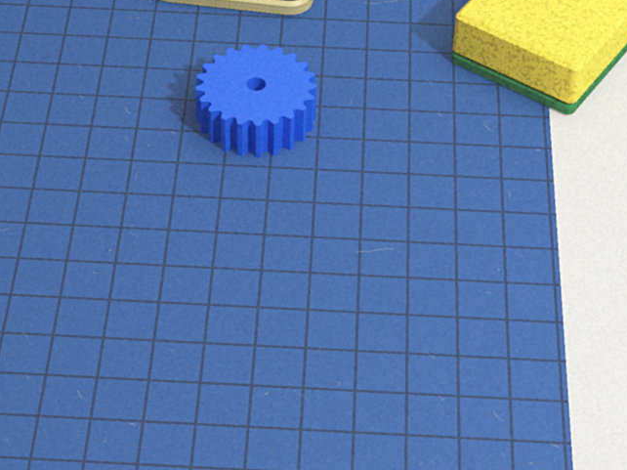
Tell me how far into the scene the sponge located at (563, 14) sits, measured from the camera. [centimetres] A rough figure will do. 81 cm.
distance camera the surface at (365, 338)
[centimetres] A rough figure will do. 72 cm.
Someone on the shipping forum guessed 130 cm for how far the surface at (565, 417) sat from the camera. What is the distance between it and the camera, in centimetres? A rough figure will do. 70 cm.
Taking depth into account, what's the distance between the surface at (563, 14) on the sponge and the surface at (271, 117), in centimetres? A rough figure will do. 14 cm.
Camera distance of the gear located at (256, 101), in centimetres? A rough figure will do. 78 cm.
